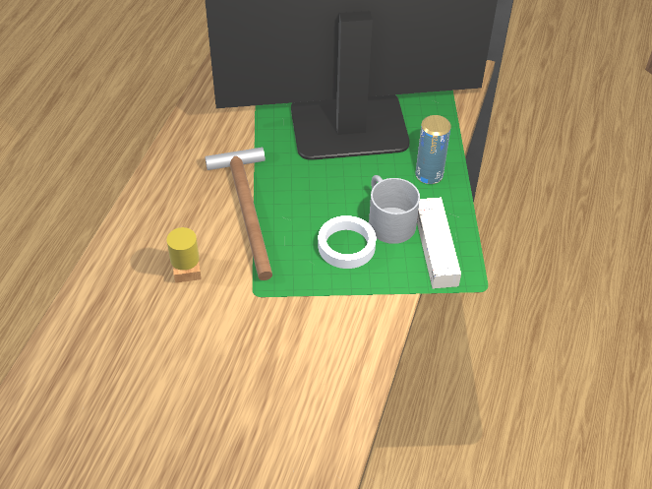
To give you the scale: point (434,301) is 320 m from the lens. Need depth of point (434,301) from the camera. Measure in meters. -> Roughly 2.41 m. The 320 m figure must have the wrong number or unit.
